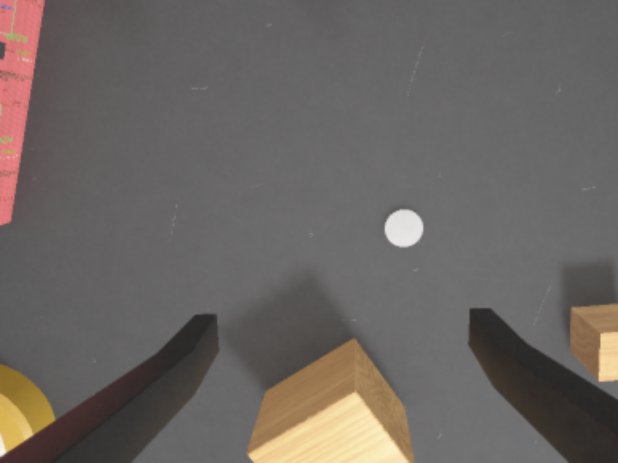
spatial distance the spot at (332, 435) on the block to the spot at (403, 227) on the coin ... 0.12 m.
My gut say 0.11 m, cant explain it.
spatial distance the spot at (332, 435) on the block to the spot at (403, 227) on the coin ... 0.12 m.
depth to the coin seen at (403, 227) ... 0.23 m.
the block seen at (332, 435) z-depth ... 0.22 m.
